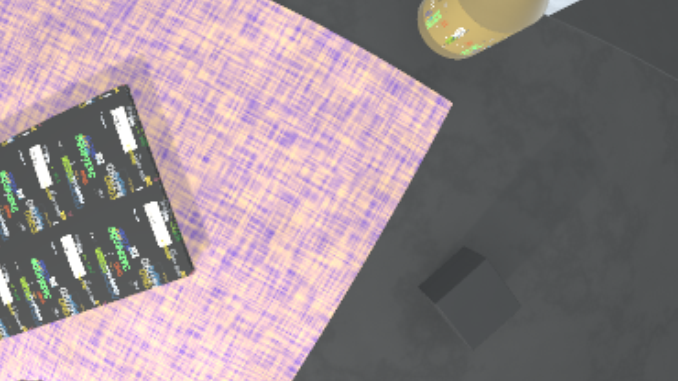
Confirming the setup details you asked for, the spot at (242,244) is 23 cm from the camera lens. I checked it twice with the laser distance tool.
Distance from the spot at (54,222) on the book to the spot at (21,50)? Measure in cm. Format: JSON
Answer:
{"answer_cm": 9.3}
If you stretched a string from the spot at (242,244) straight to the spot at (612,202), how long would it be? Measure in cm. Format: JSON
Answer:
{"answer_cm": 20.1}
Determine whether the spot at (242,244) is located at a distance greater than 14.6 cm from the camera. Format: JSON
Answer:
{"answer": true}
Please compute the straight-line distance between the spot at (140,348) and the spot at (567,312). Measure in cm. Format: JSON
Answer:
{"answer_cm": 23}
